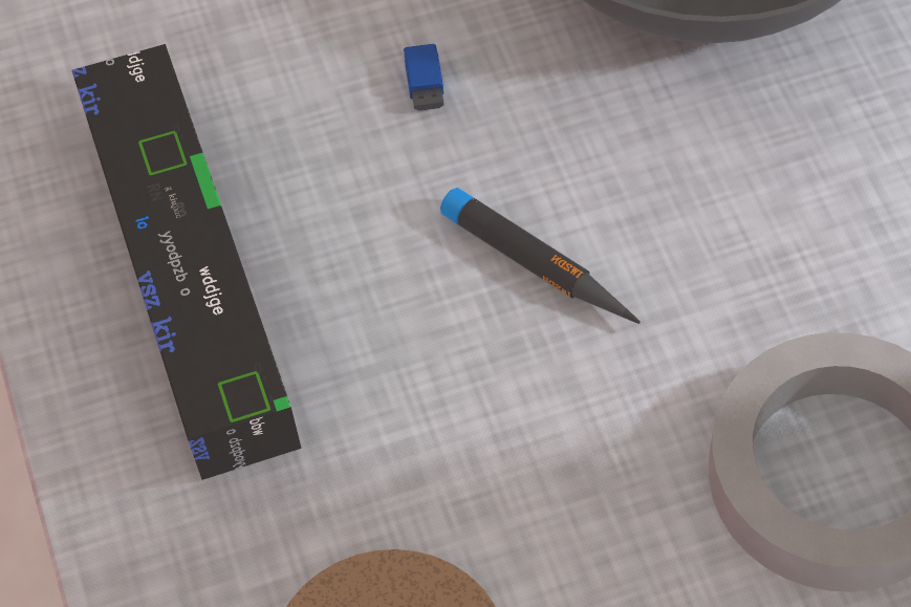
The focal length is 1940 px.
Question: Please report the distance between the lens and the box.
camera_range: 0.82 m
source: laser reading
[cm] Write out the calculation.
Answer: Depth = 82.0 cm, as given
There's nothing to calculate: the depth is 82.0 cm.
